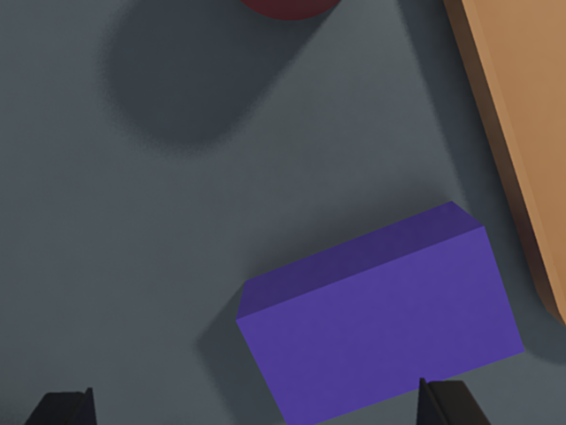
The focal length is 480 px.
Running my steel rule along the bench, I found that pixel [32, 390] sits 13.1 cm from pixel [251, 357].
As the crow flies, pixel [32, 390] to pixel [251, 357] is 13.1 cm.
